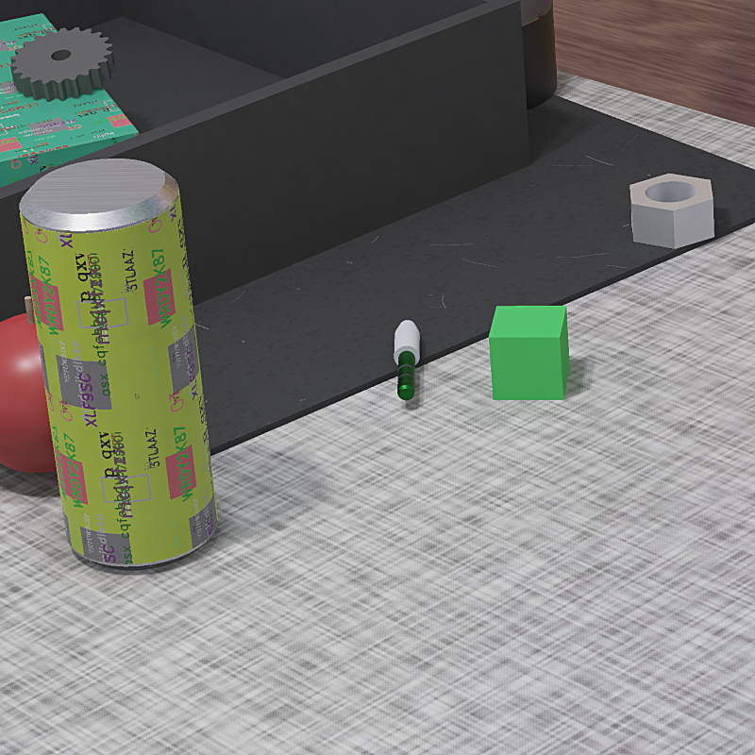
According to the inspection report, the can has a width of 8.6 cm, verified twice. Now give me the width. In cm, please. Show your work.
Actual size = 8.6 cm, as given
There's nothing to calculate: the width is 8.6 cm.
